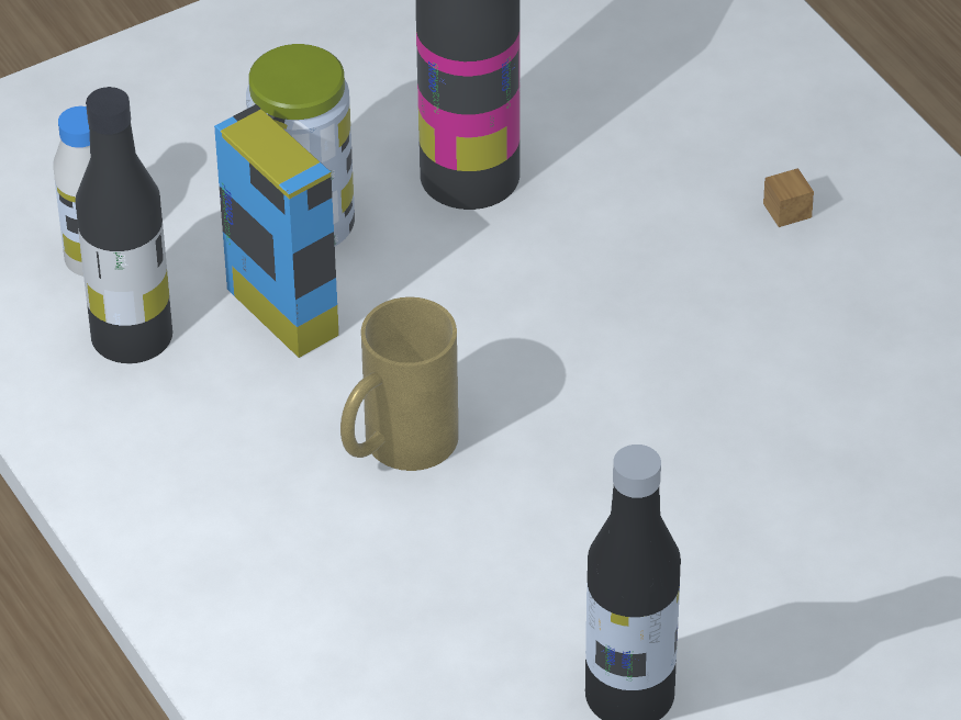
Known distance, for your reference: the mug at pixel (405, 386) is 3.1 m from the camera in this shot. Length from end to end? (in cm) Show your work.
Depth ≈ 310.0 cm (given)
Endpoints: (399, 297), (399, 469)
Size in pixels = 469 − 297 = 172 px
Focal length ≈ 3890 px
True size = depth × size in pixels / focal length = 310.0 × 172 / 3890 = 13.7 cm
